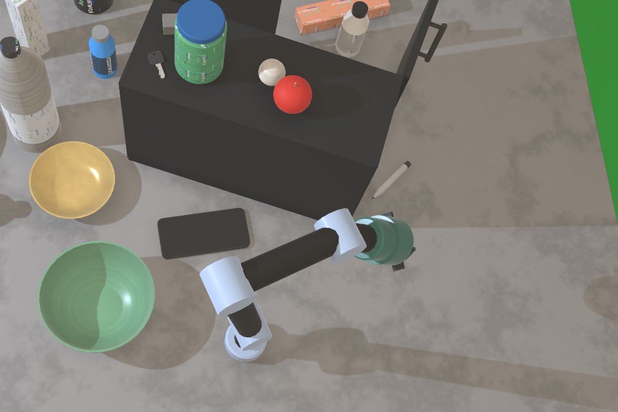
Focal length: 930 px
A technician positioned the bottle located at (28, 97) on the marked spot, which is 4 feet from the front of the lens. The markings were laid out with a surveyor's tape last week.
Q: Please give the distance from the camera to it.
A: 4 feet.
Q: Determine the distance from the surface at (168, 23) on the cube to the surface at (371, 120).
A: 1 foot.
